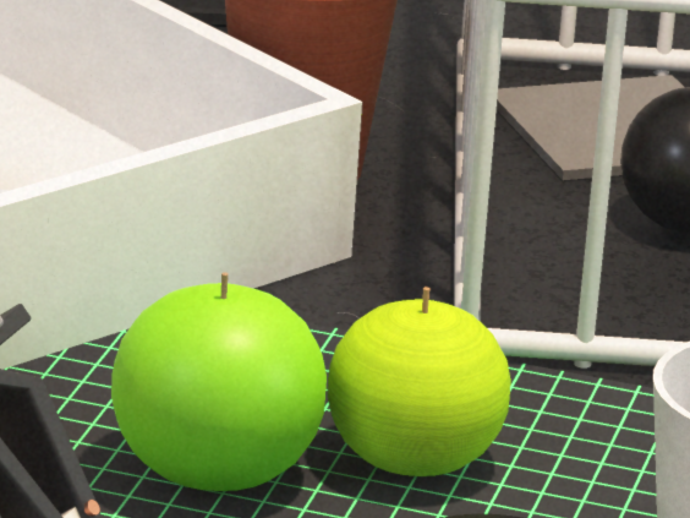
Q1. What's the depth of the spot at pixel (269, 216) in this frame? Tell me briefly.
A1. Estimated at 5 ft.

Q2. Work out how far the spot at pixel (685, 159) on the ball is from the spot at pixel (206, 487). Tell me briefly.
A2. They're about 1.1 ft apart.

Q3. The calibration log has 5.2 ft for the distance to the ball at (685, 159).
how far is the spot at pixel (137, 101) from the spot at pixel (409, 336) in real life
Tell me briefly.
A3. It comes to 1.1 ft.

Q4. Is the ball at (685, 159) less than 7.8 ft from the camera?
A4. yes

